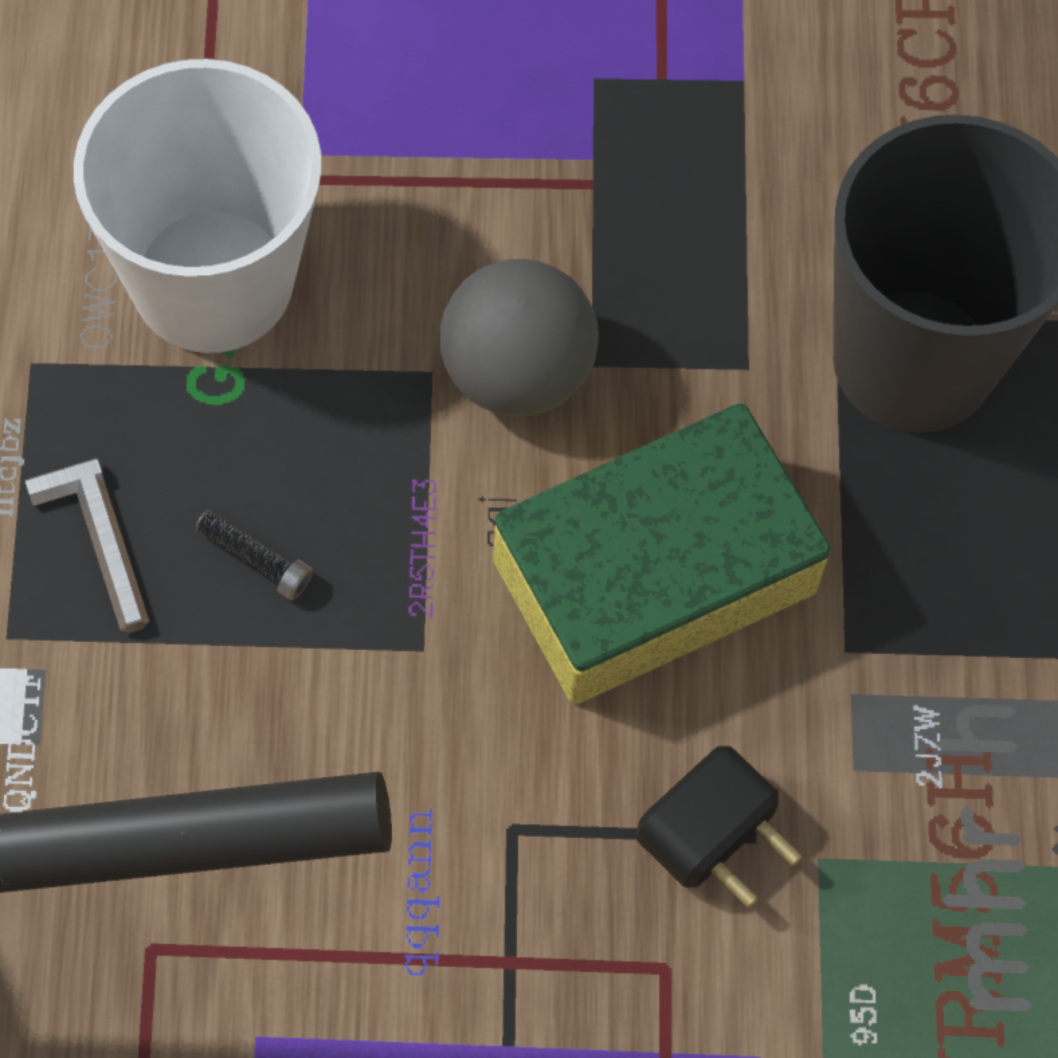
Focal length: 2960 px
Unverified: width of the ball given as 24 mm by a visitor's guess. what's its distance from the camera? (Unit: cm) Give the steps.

Physical size ≈ 5.0 cm
Edges: (441, 337), (598, 337)
Apparent size = 598 - 441 = 157 px
Depth = focal length * physical size / apparent size = 2960 * 5.0 / 157 = 94.3 cm
